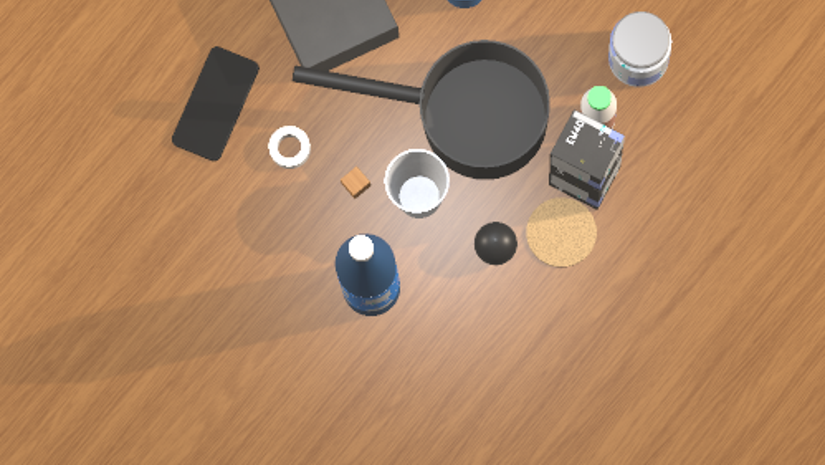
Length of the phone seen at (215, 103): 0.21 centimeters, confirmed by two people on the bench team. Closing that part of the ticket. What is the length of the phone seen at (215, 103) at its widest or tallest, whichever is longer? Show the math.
0.21 centimeters can't be right, so I'll go by the picture.
Depth: about 465.2 cm
Opposite edges: (194, 152), (236, 55)
Apparent size = sqrt((236 - 194)^2 + (152 - 55)^2) = 106 px
Focal length: about 3510 px
Physical size = depth * apparent size / focal length = 465.2 * 106 / 3510 = 14.0 cm
